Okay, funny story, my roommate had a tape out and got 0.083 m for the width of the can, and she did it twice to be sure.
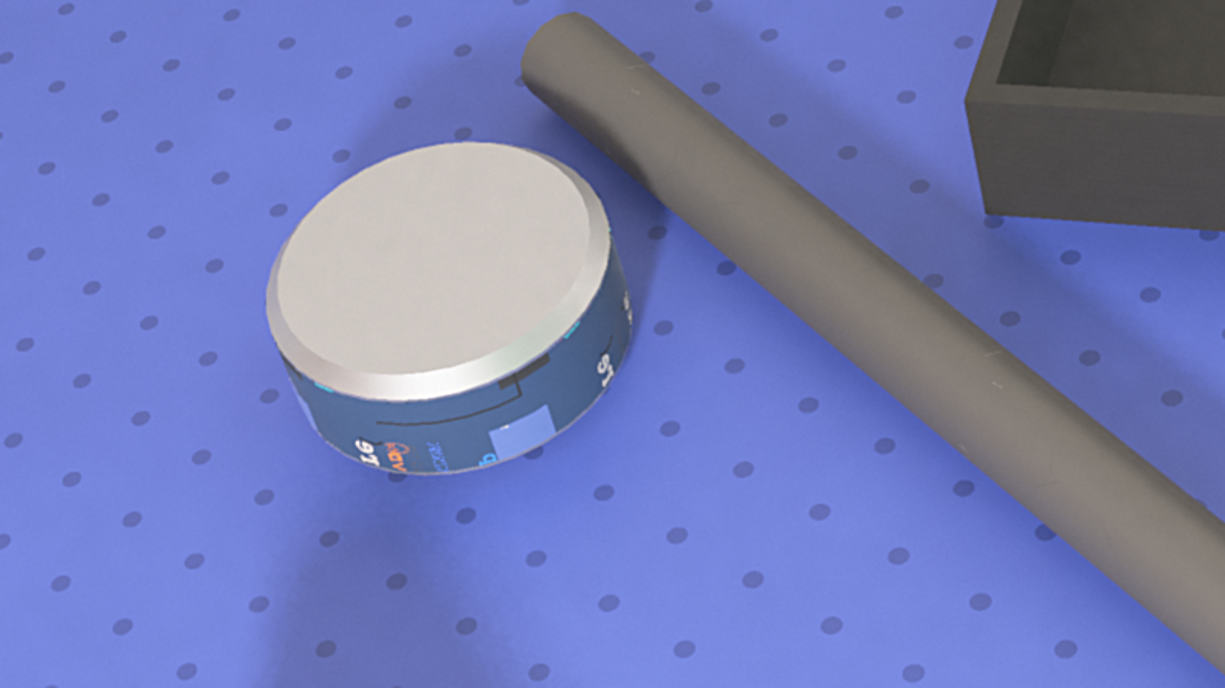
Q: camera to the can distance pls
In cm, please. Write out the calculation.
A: Real size = 8.3 cm (your figure)
Edges: (285, 363), (617, 252)
Size in the image = √((617 − 285)² + (363 − 252)²) = 350 px
Focal length ≈ 3410 px
Depth = focal length × real size ÷ size in the image = 3410 × 8.3 ÷ 350 = 80.9 cm
